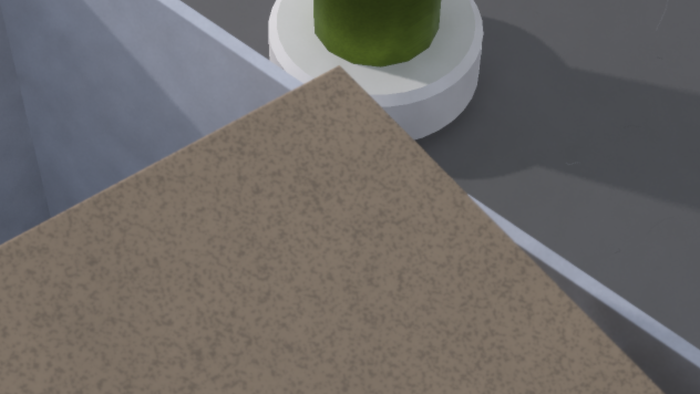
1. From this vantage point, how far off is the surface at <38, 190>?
632mm
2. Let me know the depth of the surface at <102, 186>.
589mm
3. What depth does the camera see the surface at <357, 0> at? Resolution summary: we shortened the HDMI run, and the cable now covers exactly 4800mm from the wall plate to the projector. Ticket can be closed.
672mm
